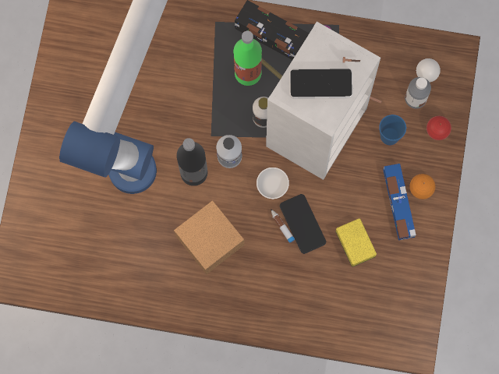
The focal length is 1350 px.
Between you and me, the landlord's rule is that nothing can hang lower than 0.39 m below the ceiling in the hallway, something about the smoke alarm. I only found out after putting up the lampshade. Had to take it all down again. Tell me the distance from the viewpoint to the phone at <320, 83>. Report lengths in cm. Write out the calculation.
True size ≈ 15.4 cm
Edge pixels: (289, 83), (351, 82)
Size in the image = √((351 − 289)² + (83 − 82)²) = 62 px
Depth = focal length × true size / size in the image = 1350 × 15.4 / 62 = 335.3 cm
